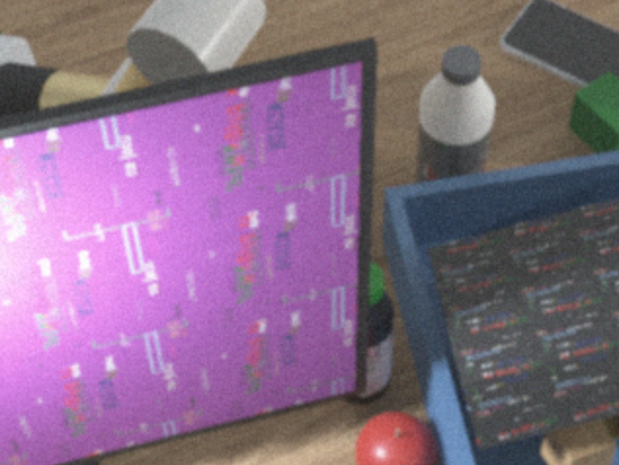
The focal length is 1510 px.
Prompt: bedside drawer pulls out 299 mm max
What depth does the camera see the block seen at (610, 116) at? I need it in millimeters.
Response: 1264 mm

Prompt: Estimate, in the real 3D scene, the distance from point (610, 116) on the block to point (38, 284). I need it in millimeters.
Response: 583 mm

